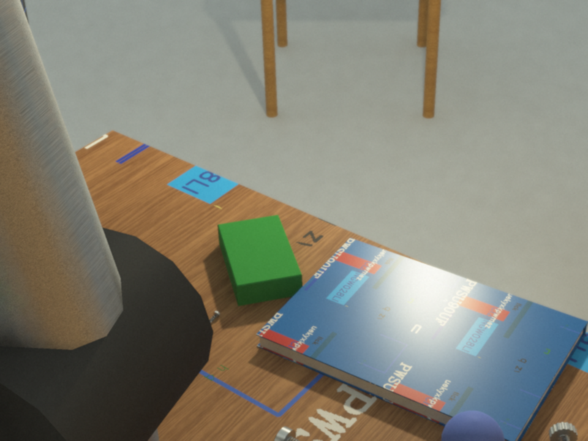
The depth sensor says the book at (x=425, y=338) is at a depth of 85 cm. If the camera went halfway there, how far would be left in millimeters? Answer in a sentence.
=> It works out to 425 mm.
